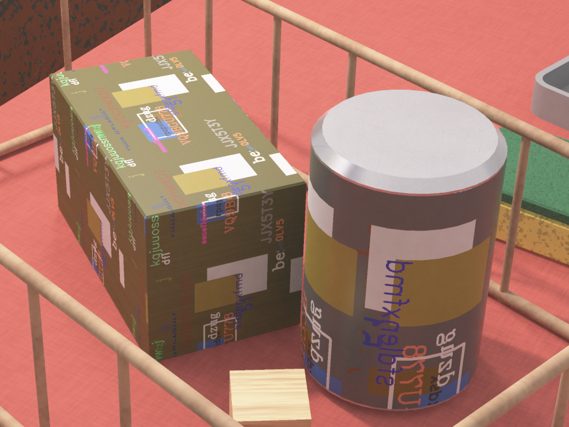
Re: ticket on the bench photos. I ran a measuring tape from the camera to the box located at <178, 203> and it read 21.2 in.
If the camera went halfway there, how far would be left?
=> 10.6 in
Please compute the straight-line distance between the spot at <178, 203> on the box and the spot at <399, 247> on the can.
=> 3.7 in
